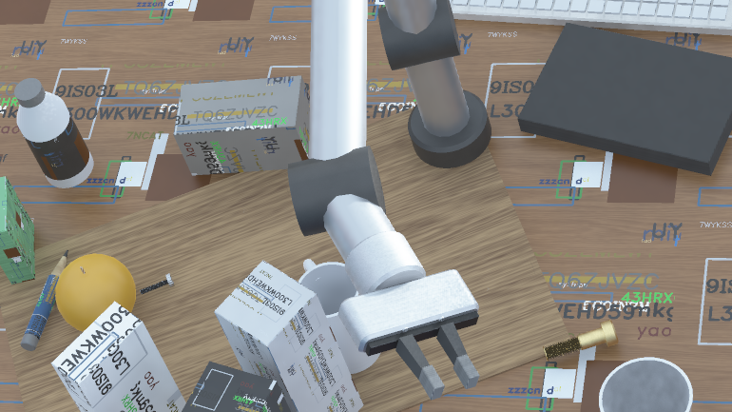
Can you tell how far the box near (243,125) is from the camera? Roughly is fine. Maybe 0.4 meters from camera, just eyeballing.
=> About 2.5 meters
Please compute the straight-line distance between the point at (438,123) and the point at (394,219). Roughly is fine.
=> About 0.1 meters
